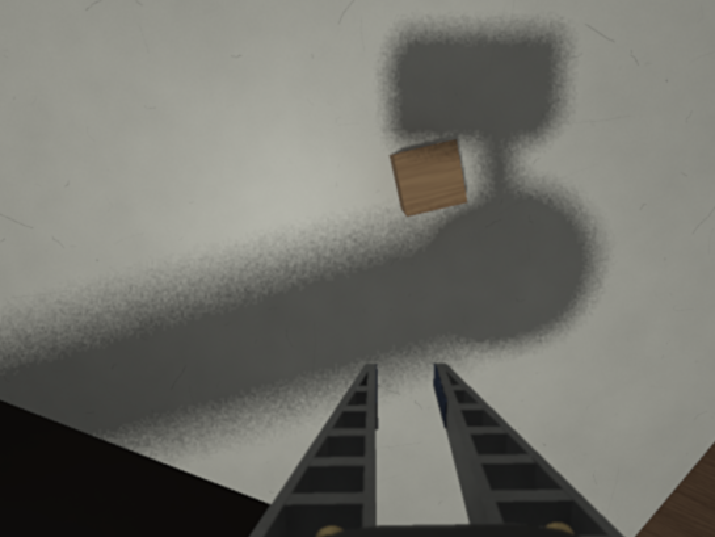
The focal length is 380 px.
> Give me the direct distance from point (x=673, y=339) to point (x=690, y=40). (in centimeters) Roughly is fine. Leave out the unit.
15
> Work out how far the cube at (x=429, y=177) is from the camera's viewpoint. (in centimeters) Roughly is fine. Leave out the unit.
16
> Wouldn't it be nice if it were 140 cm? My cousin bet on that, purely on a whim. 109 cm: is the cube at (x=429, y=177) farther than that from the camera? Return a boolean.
False
